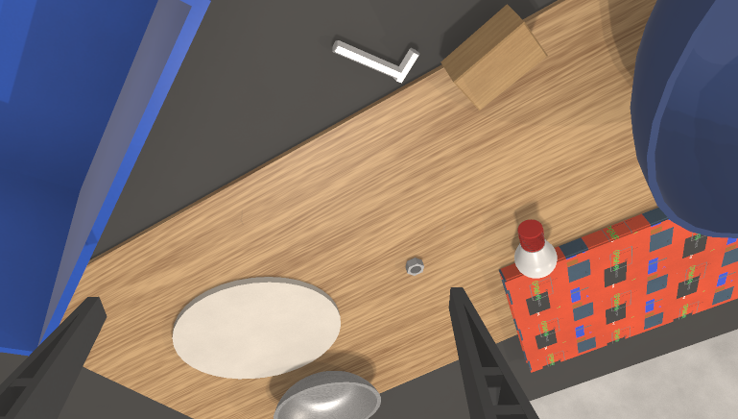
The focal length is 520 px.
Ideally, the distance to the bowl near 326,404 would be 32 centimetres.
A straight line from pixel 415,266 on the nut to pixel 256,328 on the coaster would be 10.5 centimetres long.
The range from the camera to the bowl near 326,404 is 40.7 centimetres.
